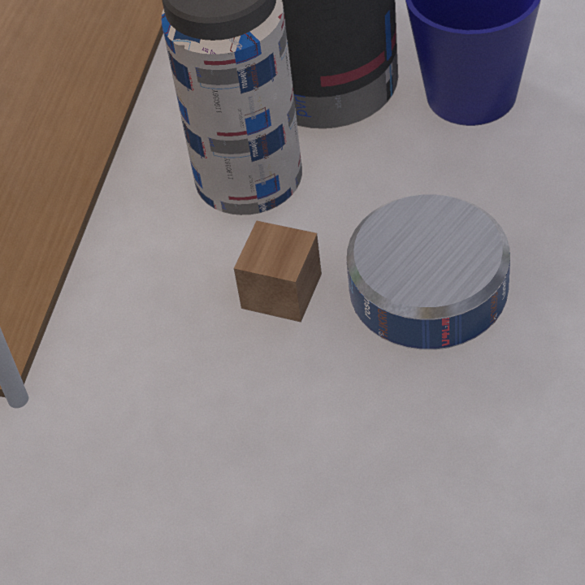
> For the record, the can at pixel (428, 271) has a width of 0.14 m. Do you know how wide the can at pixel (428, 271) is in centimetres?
14 cm
